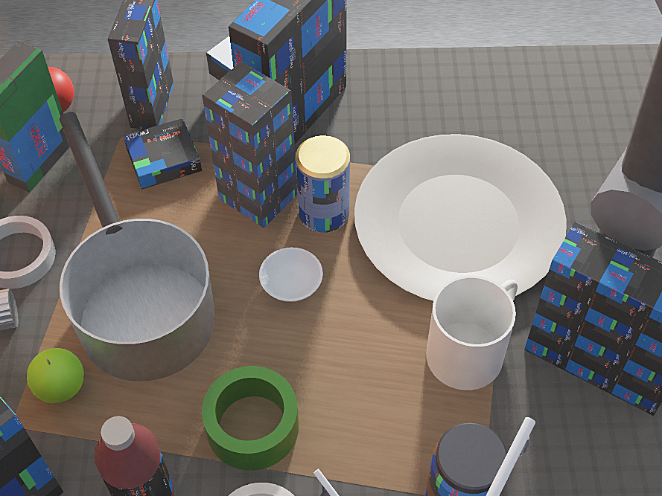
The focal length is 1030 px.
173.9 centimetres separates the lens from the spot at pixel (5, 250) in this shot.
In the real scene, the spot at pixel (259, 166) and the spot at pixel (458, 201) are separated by 37.2 centimetres, point to point.
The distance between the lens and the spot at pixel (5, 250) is 173.9 centimetres.
